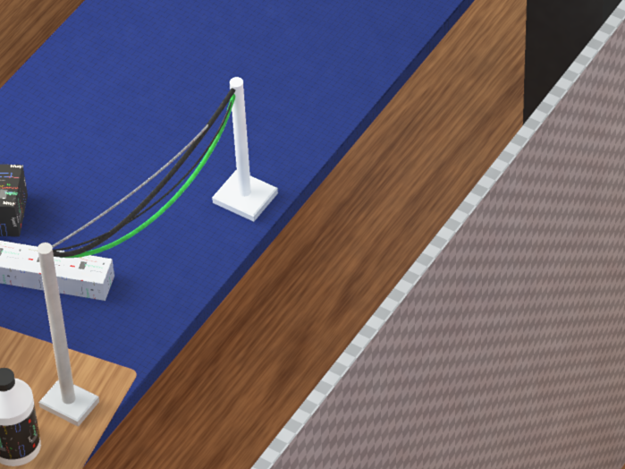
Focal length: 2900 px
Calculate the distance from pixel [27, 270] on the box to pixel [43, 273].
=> ~0.34 metres
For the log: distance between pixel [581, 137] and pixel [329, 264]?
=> ~1.28 metres
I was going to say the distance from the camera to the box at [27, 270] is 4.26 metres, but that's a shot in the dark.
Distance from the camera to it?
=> ~4.09 metres
